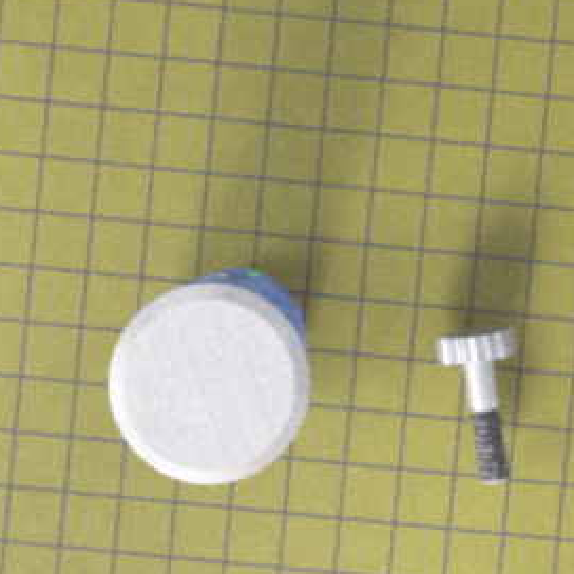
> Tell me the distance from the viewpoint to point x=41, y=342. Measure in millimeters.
406 mm
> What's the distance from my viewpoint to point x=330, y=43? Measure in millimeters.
399 mm
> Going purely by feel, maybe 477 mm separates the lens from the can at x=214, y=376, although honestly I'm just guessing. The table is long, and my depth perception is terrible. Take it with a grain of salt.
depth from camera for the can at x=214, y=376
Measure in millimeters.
271 mm
